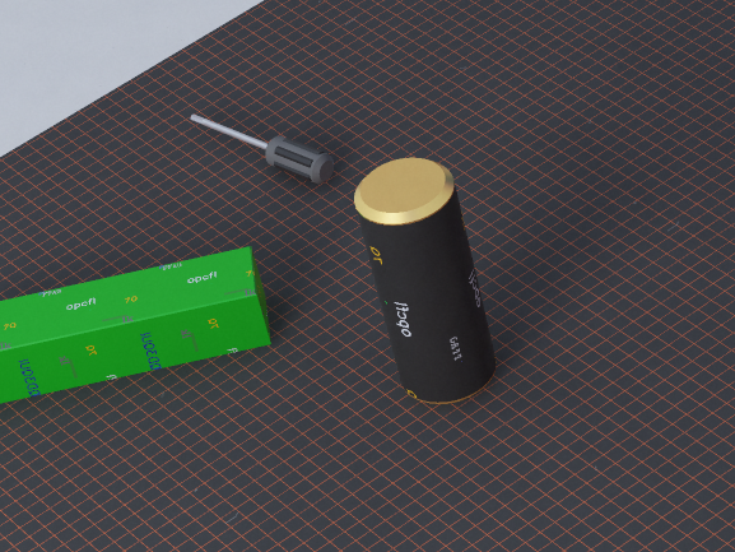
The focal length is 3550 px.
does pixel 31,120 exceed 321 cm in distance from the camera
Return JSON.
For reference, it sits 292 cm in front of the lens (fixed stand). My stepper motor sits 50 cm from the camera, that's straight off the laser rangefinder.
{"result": false}
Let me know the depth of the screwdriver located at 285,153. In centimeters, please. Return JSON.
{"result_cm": 182}
